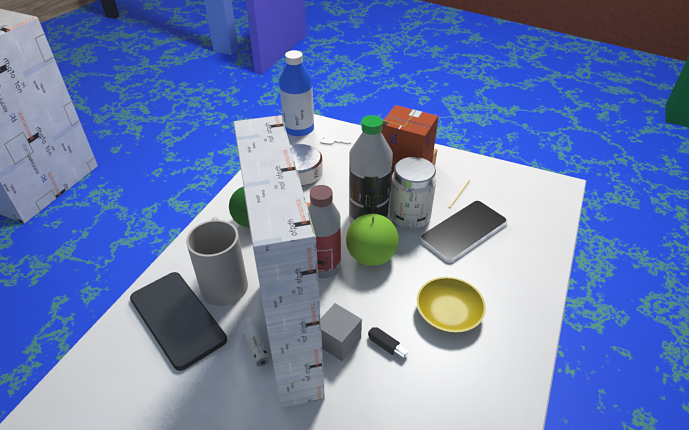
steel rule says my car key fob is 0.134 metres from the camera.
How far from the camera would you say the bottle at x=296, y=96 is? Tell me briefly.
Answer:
Close to 0.968 metres.
